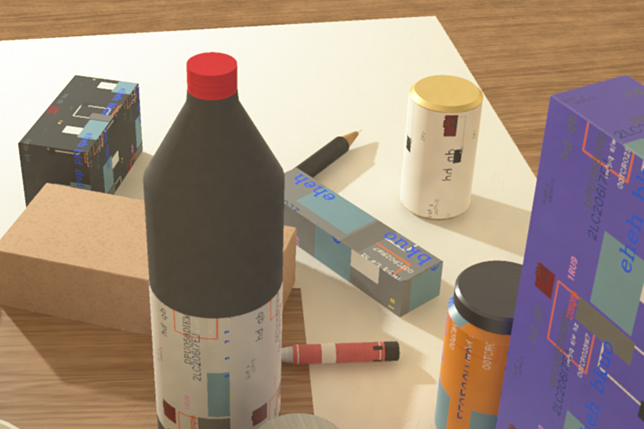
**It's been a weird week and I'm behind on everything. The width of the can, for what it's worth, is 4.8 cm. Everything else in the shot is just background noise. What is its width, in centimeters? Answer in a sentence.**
Edge to edge, the can spans 4.8 cm.

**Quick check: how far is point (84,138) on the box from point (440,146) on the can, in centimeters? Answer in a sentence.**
Measured in 3D, the distance from point (84,138) on the box to point (440,146) on the can is 24 cm.

